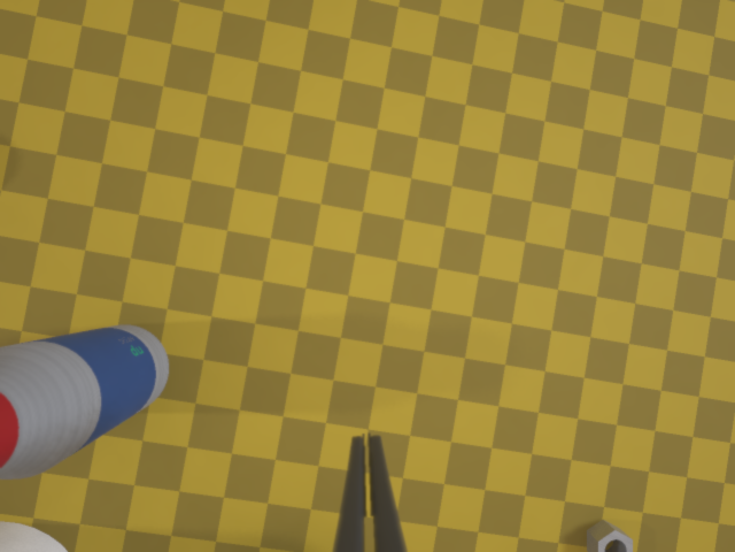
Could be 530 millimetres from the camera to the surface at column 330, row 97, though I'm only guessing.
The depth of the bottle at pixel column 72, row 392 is 138 millimetres.
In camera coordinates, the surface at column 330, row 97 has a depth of 219 millimetres.
